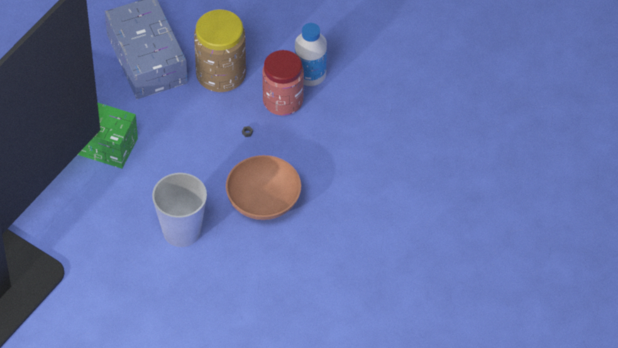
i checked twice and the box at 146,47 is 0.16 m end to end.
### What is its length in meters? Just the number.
0.16

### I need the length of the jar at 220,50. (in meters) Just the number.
0.14

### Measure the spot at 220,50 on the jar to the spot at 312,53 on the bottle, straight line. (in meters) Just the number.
0.15

